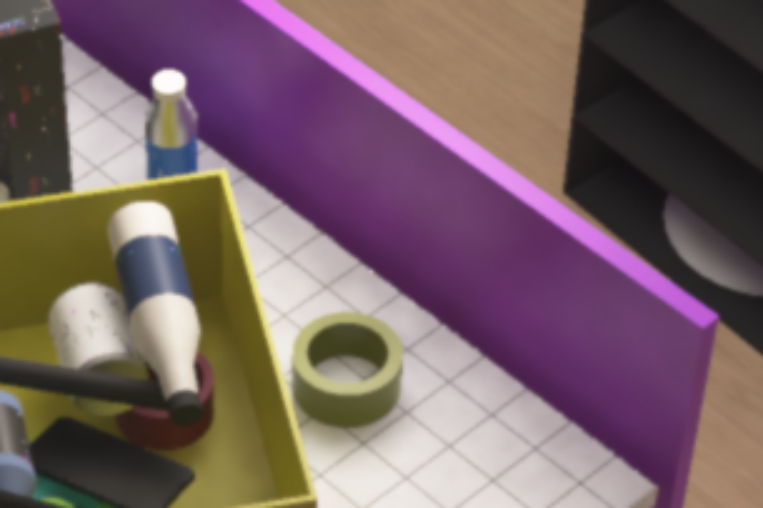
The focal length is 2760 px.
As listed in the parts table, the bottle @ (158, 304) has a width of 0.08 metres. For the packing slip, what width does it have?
According to the information above, 0.08 metres.
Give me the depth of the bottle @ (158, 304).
The depth is 3.4 metres.
